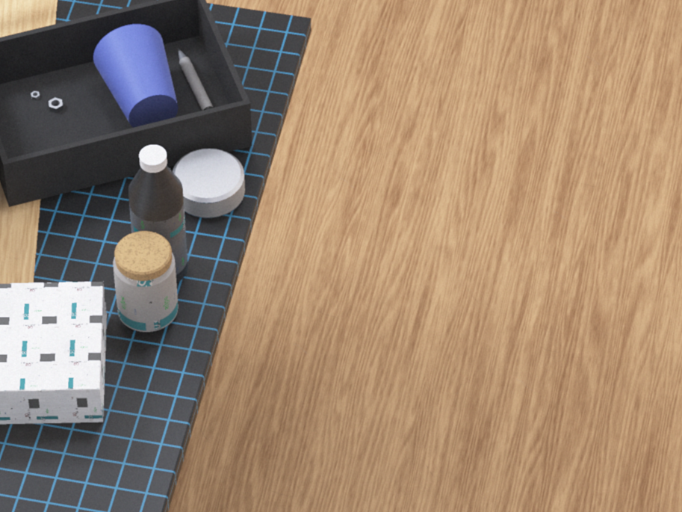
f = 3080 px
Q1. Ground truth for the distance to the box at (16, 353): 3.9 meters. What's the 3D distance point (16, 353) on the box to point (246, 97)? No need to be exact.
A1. 0.5 meters.

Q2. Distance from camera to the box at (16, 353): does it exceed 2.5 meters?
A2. Yes.

